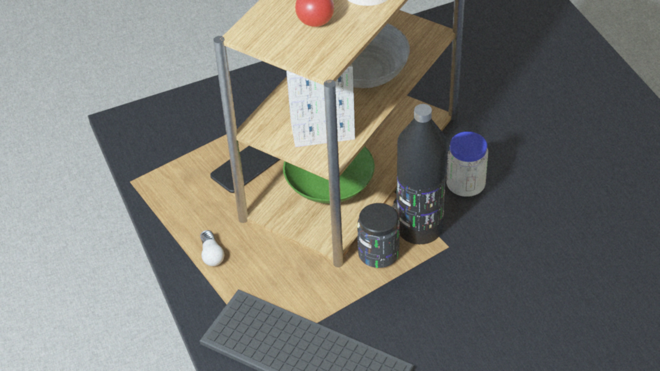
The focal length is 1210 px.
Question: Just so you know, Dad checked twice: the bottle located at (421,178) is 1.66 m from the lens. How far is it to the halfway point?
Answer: 0.83 m

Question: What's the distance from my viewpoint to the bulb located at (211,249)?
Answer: 1.73 m

